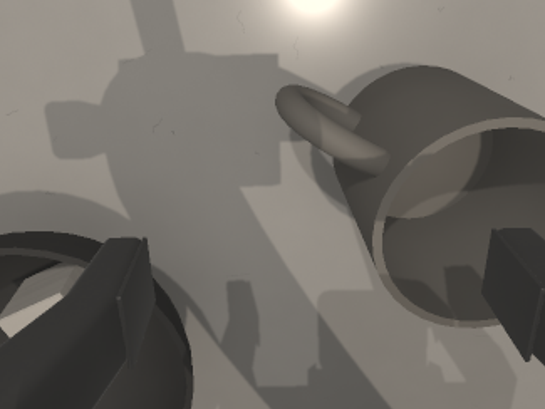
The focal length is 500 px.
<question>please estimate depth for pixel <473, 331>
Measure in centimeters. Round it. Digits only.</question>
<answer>28</answer>
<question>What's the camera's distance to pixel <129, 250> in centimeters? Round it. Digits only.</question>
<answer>11</answer>
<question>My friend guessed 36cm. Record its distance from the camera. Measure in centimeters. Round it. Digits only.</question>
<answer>11</answer>
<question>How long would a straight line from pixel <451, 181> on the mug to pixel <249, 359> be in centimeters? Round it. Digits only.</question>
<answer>14</answer>
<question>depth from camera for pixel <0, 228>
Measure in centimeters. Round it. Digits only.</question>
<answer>23</answer>
